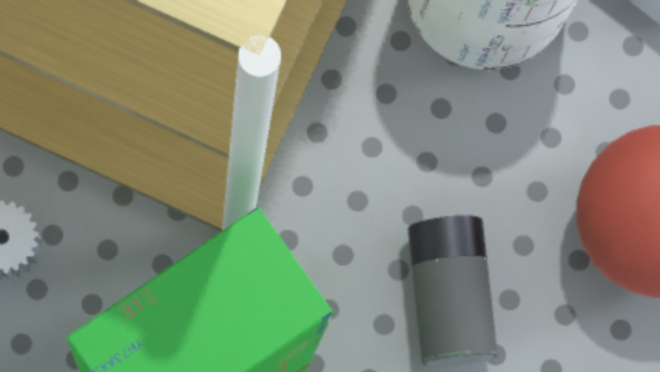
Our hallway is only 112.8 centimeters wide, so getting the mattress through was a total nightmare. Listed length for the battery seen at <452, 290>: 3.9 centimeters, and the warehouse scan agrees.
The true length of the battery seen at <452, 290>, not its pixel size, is 3.9 centimeters.
